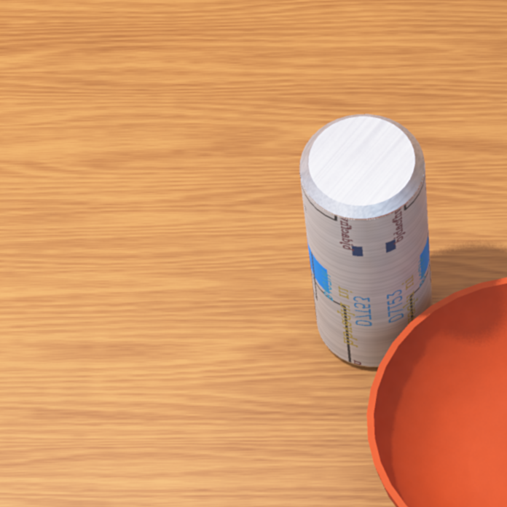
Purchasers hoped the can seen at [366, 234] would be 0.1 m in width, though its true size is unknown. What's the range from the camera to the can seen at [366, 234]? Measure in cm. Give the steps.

Actual size ≈ 5.2 cm
Opposite edges: (308, 247), (428, 233)
Size in the image = sqrt((428 - 308)^2 + (247 - 233)^2) = 121 px
Focal length ≈ 3250 px
Depth = focal length * actual size / size in the image = 3250 * 5.2 / 121 = 139.7 cm
